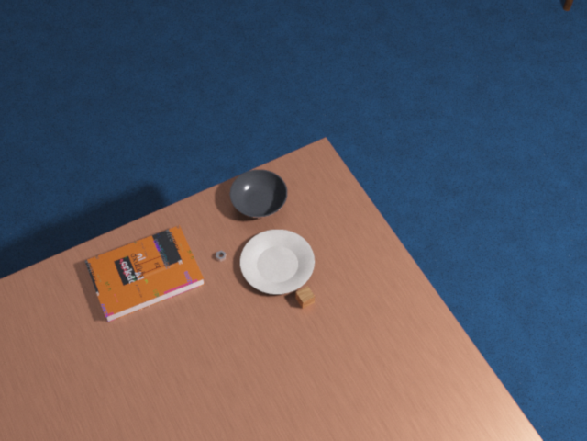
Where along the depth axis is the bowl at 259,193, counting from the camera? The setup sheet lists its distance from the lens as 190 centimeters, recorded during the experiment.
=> 190 centimeters.
